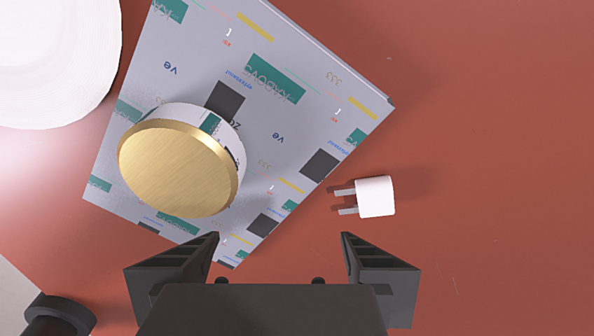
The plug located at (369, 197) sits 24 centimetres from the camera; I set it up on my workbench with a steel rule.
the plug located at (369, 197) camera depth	24 centimetres
